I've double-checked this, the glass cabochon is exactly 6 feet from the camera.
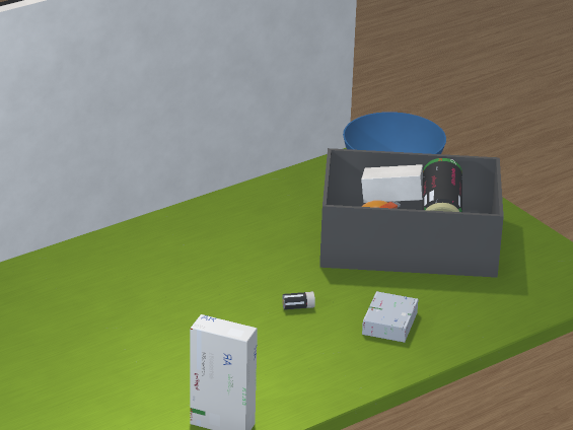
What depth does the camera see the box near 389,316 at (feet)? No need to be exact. Approximately 10 feet
